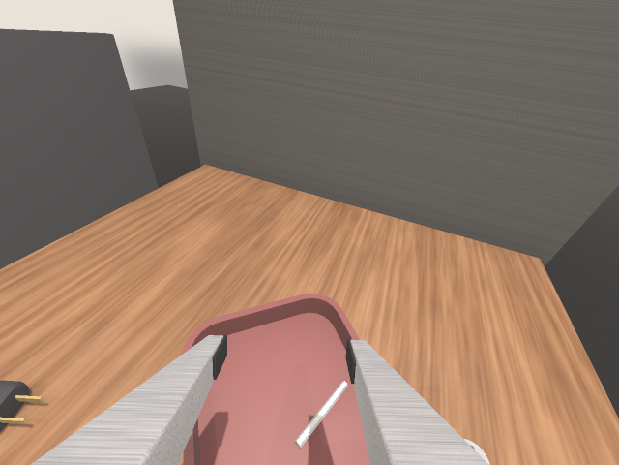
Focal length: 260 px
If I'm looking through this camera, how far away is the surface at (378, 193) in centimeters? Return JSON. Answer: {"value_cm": 41.5}
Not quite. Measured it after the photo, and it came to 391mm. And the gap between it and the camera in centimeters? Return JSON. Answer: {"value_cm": 39.1}
